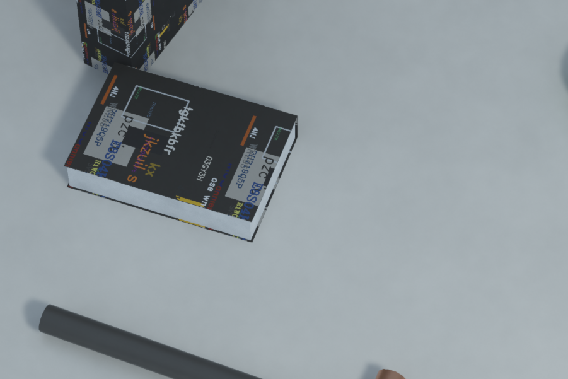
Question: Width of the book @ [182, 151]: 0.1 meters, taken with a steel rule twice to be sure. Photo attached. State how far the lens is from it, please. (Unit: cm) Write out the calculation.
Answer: Real span = 10.0 cm, as given
Opposite edges: (161, 215), (200, 87)
Span in pixels = sqrt((200 - 161)^2 + (215 - 87)^2) = 134 px
Focal length ≈ 2460 px
Depth = focal length * real span / span in pixels = 2460 * 10.0 / 134 = 183.6 cm
